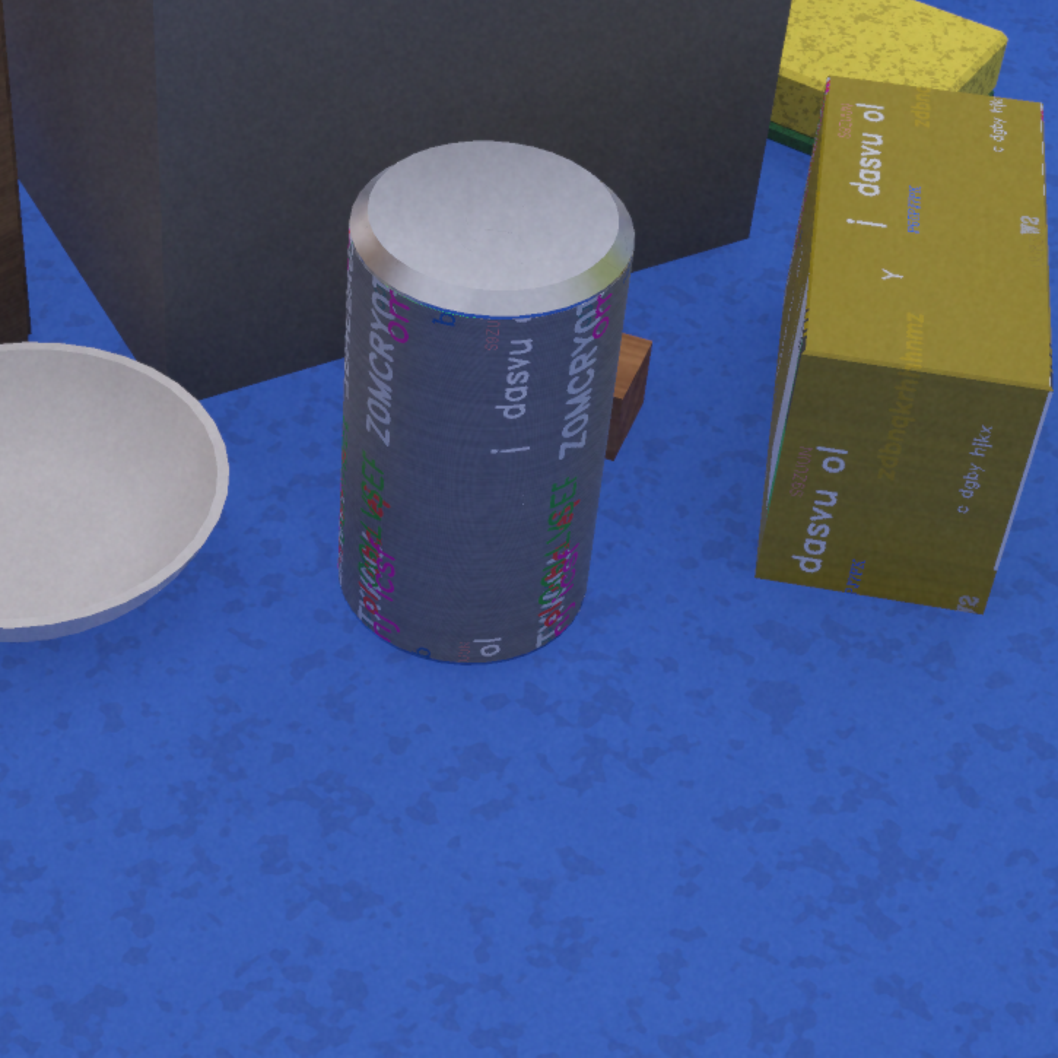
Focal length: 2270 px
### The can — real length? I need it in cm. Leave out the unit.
13.2

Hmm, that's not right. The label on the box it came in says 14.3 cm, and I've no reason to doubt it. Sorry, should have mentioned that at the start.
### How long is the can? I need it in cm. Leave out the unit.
14.3

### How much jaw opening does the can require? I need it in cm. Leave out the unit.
6.9

